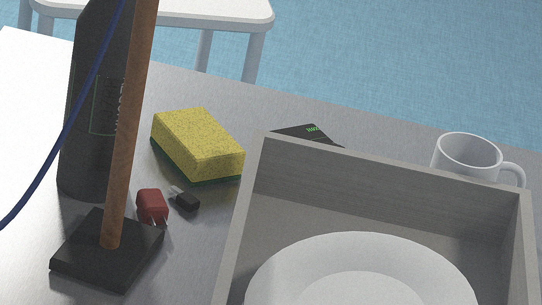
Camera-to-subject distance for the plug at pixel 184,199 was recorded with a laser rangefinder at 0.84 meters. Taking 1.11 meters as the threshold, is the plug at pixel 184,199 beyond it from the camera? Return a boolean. false
